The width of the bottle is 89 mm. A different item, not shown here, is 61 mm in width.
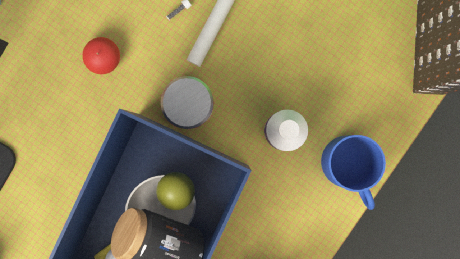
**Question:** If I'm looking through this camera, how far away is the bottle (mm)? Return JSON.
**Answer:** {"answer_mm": 1557}

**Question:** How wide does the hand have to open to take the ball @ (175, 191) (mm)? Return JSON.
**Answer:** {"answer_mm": 77}

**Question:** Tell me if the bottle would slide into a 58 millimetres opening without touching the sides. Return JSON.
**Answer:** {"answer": false}

